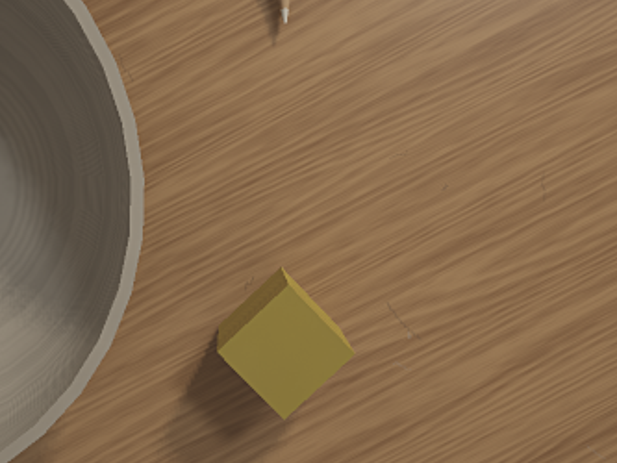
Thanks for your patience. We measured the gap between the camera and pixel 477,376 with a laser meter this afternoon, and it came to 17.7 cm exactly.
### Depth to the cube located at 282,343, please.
It's 14.6 cm away.

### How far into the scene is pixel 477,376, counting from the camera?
From what you told me, 17.7 cm.

